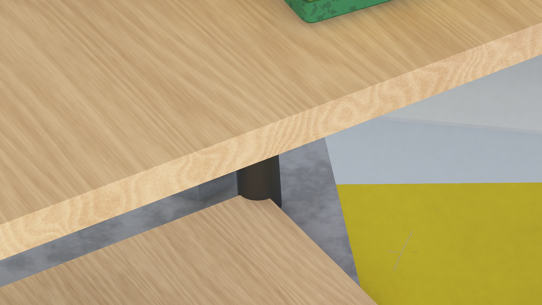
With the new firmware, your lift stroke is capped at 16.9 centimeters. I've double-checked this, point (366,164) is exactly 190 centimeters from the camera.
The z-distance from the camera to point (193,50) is 38.9 centimeters.
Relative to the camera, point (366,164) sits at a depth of 190 centimeters.
